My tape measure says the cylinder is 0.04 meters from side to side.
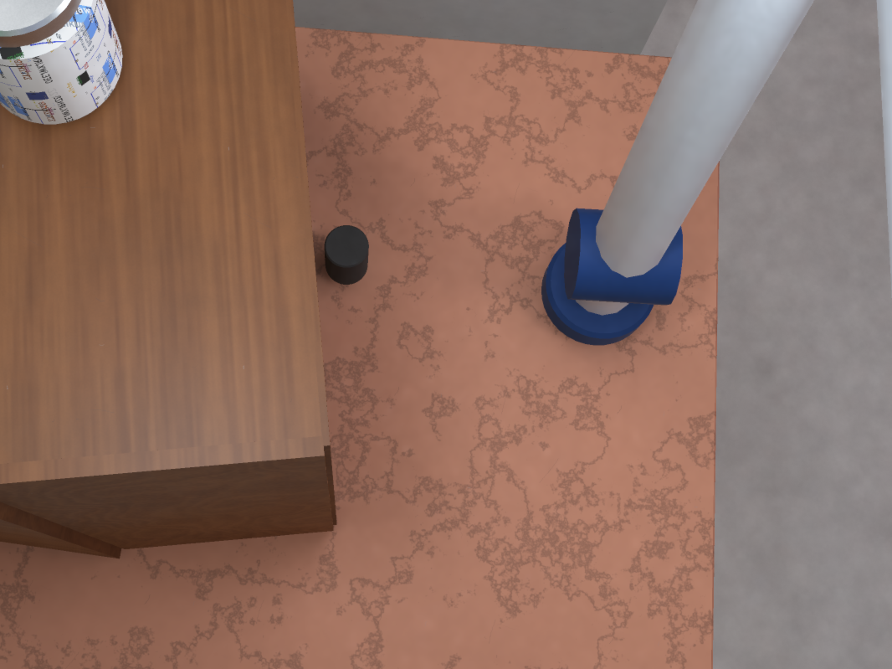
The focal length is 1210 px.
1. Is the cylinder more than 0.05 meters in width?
Nope
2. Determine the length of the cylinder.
It's 0.06 meters long.
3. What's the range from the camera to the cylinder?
1.14 meters.
